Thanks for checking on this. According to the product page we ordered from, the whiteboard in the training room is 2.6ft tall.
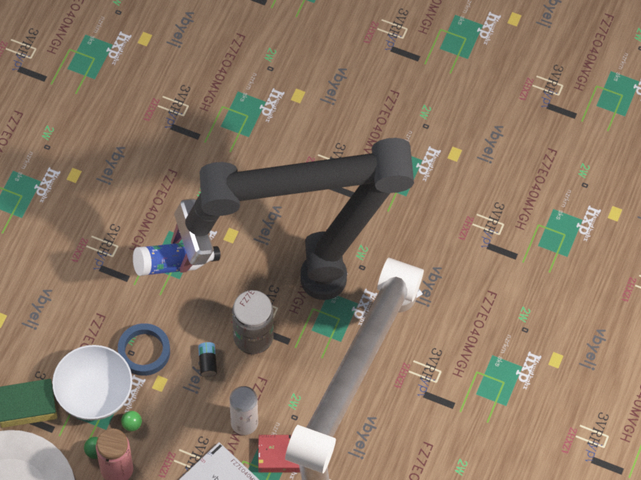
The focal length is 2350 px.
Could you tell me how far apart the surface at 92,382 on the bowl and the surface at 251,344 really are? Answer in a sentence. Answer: Measured in 3D, the distance from the surface at 92,382 on the bowl to the surface at 251,344 is 1.1ft.
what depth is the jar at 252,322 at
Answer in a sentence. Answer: The distance between the lens and the jar at 252,322 is 14.8ft.
